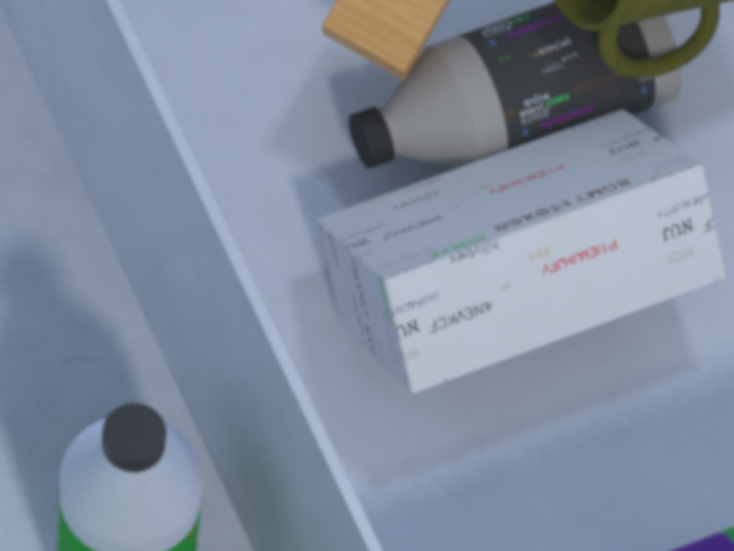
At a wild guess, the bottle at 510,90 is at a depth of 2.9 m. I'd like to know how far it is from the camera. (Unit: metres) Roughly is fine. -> 2.4 m
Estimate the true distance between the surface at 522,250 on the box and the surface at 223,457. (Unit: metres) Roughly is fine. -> 0.2 m
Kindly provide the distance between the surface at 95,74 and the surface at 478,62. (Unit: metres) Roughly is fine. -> 0.2 m
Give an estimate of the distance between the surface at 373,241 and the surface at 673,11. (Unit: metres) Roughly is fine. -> 0.2 m
